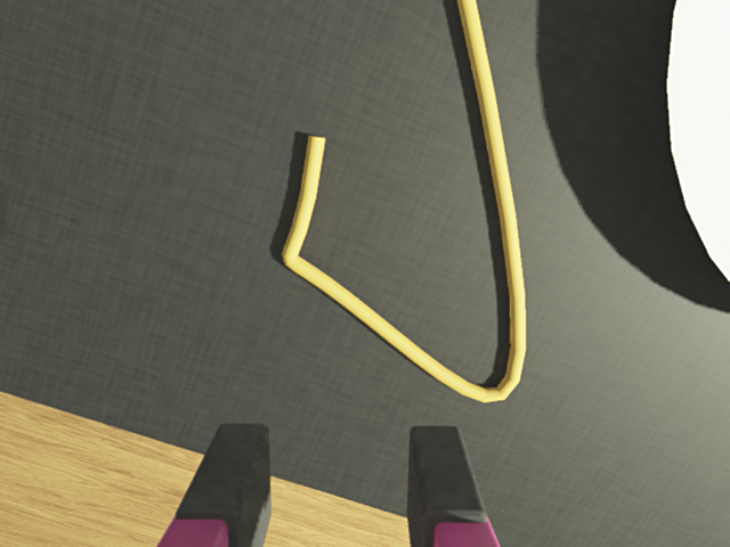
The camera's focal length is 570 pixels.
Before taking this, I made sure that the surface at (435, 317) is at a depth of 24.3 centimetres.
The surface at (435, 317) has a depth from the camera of 24.3 centimetres.
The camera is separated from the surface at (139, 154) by 21.7 centimetres.
